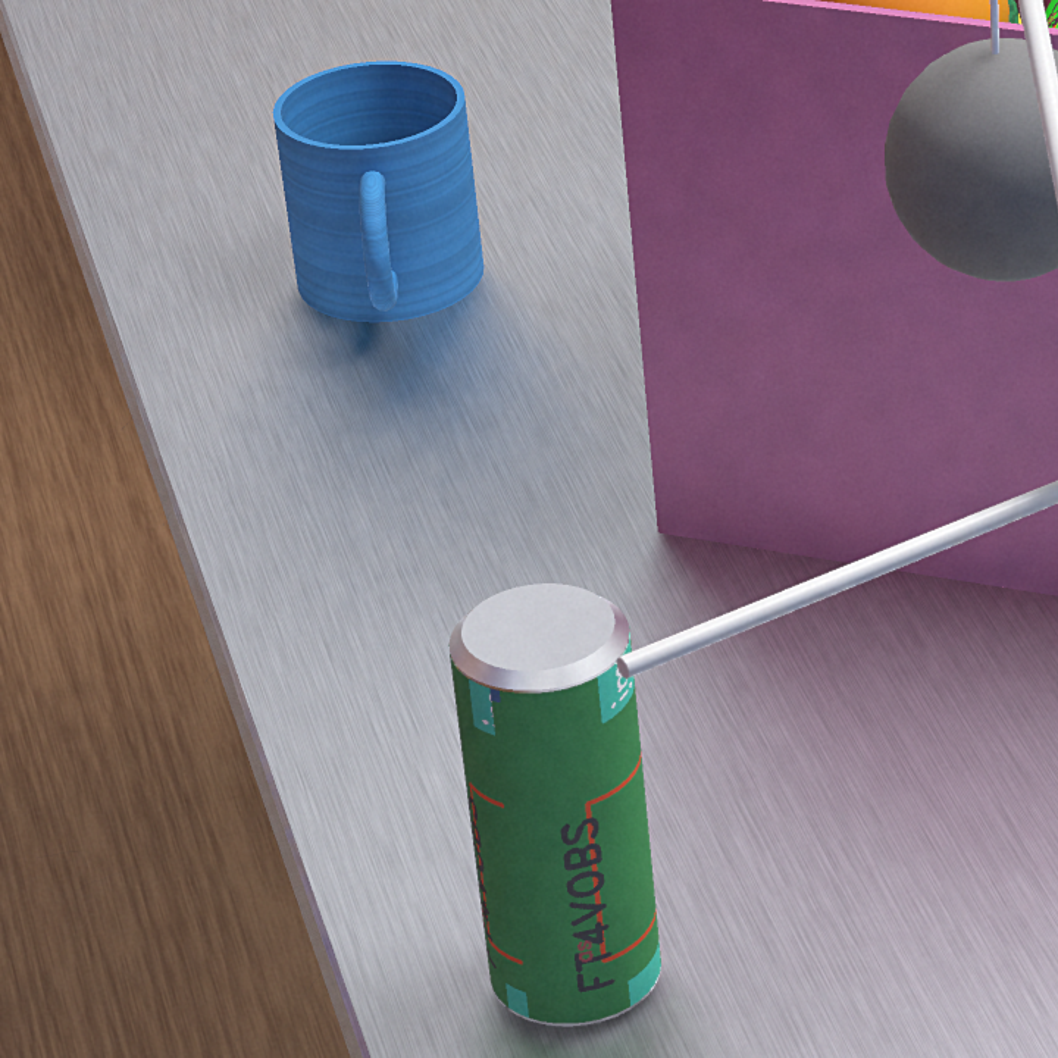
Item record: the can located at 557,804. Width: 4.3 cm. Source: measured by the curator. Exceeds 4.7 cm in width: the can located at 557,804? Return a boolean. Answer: false
